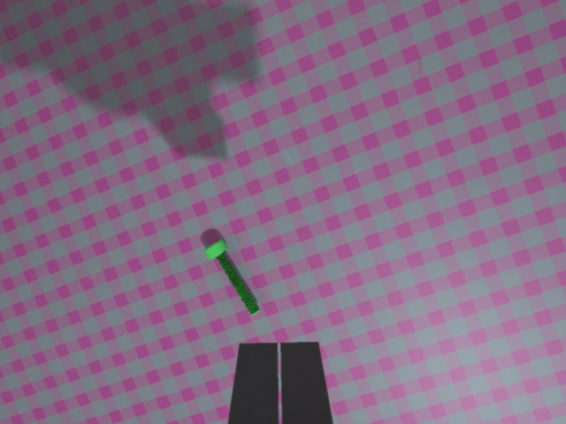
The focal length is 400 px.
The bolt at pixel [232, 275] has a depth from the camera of 8 inches.
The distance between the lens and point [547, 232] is 8 inches.
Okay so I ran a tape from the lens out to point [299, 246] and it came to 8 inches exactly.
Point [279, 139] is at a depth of 8 inches.
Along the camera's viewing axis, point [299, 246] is 8 inches out.
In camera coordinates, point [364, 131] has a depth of 8 inches.
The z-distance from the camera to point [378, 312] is 8 inches.
